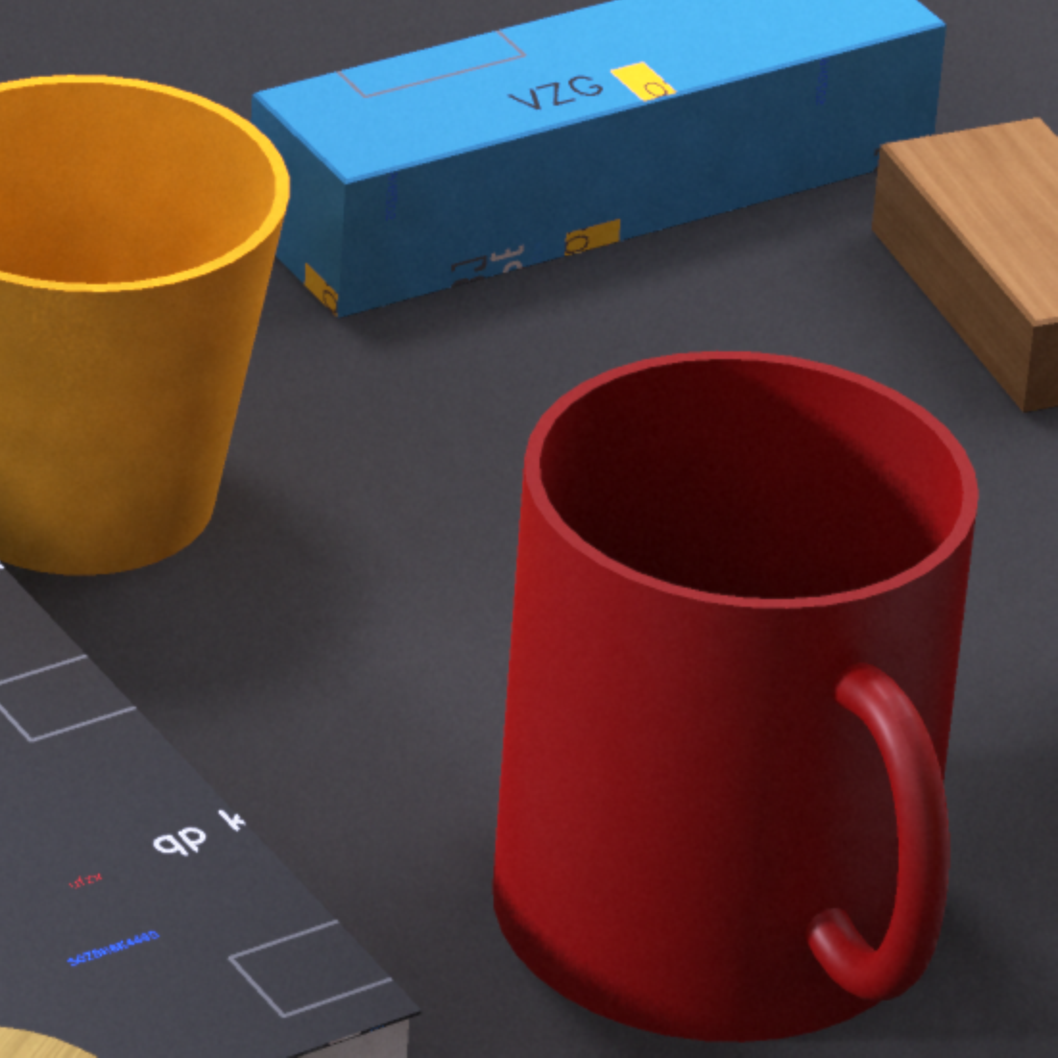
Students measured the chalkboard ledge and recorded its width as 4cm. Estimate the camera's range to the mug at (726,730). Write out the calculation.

Actual size: about 8.9 cm
Opposite edges: (509, 678), (951, 713)
Size in pixels = sqrt((951 - 509)^2 + (713 - 678)^2) = 443 px
Focal length: about 6670 px
Depth = focal length * actual size / size in pixels = 6670 * 8.9 / 443 = 134.0 cm
